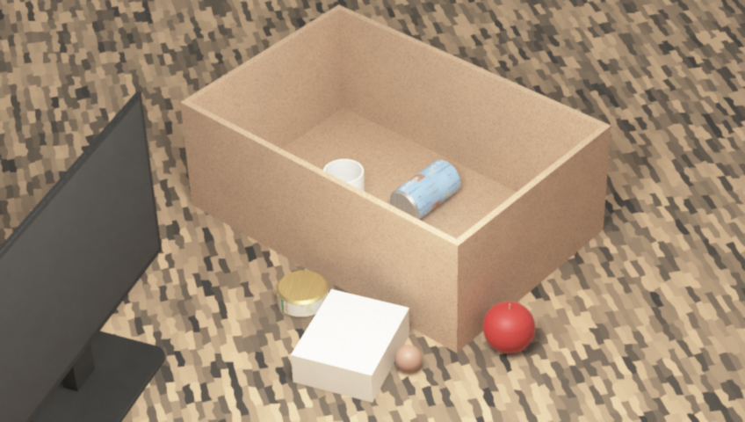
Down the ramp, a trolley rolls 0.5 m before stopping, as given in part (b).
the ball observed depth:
2.65 m
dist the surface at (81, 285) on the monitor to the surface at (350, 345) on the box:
0.42 m
